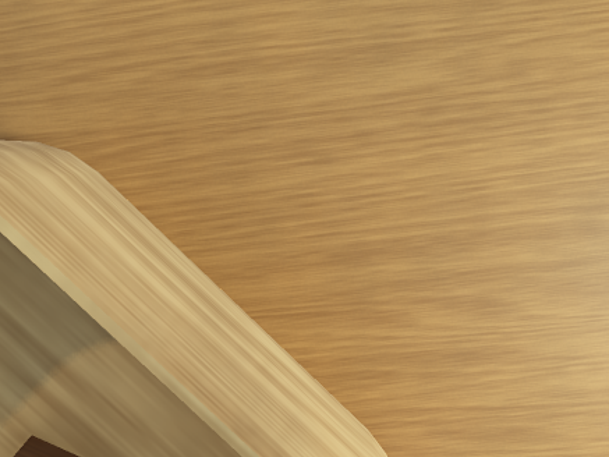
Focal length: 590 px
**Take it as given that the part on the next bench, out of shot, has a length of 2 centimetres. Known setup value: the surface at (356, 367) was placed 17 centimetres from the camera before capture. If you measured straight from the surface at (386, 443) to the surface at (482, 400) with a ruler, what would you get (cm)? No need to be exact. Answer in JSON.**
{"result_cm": 3}

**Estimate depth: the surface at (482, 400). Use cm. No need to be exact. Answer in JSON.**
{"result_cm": 17}

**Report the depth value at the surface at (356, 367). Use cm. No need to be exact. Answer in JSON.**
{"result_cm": 17}

